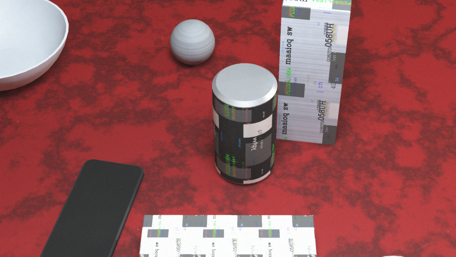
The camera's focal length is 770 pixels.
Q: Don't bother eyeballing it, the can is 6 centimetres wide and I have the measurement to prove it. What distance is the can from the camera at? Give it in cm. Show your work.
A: Physical size ≈ 6.0 cm (your figure)
Endpoints: (213, 123), (275, 123)
Apparent size = 275 - 213 = 62 px
Distance = focal length * physical size / apparent size = 770 * 6.0 / 62 = 74.5 cm
